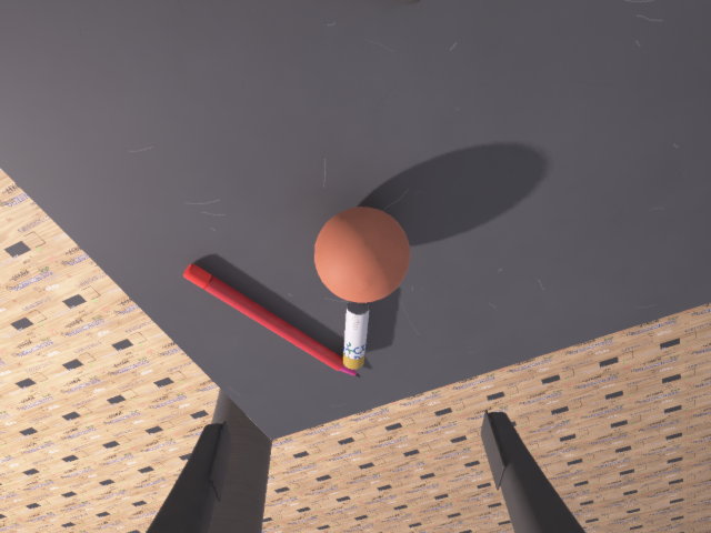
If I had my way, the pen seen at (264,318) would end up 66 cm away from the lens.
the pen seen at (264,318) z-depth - 28 cm
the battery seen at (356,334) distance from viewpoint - 29 cm
